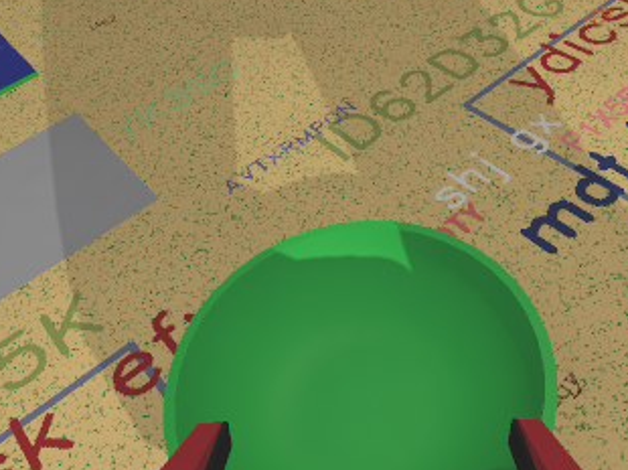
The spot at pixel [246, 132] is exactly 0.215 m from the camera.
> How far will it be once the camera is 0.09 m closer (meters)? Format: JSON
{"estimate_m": 0.125}
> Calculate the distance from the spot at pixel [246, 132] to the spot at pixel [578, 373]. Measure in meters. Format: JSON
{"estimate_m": 0.149}
